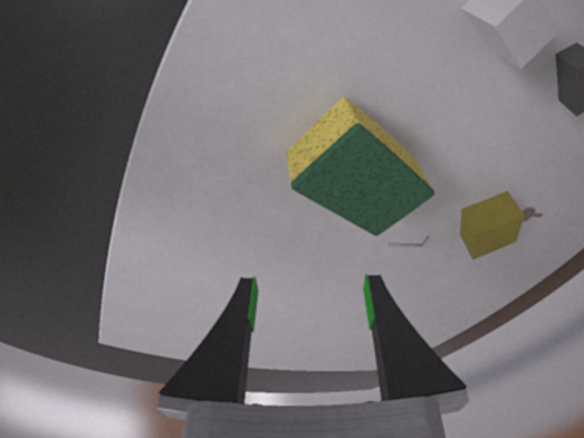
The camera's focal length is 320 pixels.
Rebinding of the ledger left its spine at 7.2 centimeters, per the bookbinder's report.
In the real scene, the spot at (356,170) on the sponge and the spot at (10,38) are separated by 124 centimeters, point to point.
